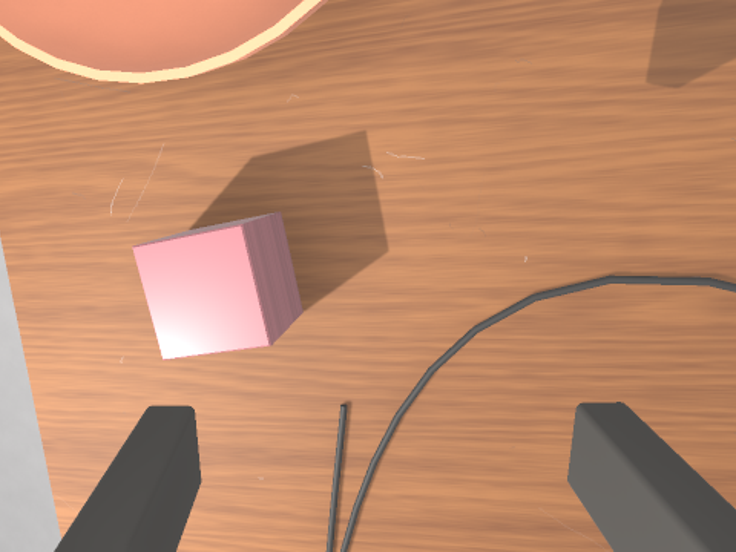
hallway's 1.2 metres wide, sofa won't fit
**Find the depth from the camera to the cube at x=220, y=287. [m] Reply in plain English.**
Along the camera's viewing axis, the cube at x=220, y=287 is 0.188 metres out.

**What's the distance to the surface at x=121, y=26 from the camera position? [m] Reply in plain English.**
The depth at the surface at x=121, y=26 is 0.193 metres.

